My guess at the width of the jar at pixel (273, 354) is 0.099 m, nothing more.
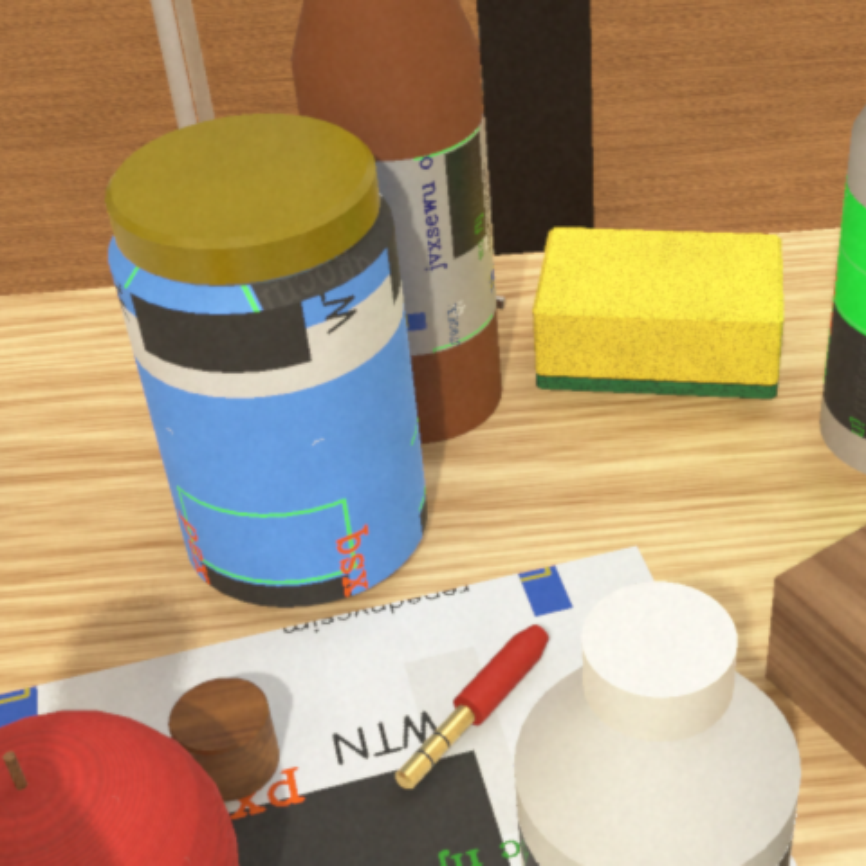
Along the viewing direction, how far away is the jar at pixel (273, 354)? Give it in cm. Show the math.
Actual span ≈ 7.8 cm
Edges: (144, 394), (405, 324)
Span in the image = √((405 - 144)² + (394 - 324)²) = 270 px
Focal length ≈ 1410 px
Depth = focal length · actual span / span in the image = 1410 · 7.8 / 270 = 40.7 cm
